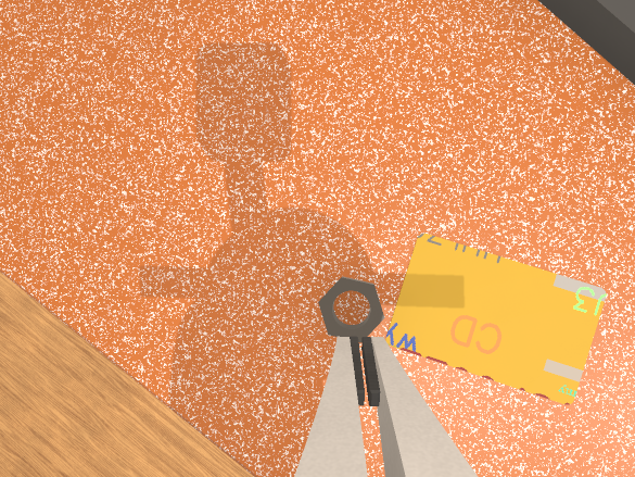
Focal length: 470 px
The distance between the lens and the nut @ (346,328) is 20.5 centimeters.
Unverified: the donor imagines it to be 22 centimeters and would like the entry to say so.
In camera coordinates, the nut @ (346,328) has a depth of 20.5 centimeters.
